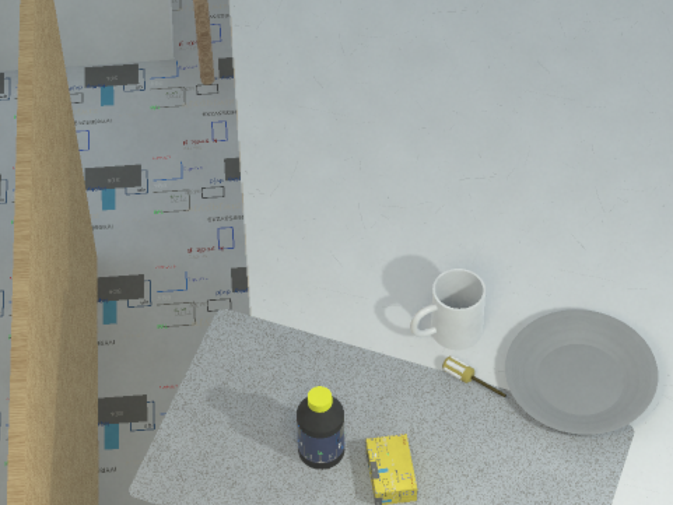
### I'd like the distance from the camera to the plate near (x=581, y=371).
approx. 2.63 m

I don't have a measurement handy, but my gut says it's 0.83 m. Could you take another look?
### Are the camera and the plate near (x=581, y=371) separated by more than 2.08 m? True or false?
true

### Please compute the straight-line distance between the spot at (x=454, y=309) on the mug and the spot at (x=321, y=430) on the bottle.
approx. 0.25 m

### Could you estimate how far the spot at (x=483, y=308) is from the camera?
approx. 2.62 m

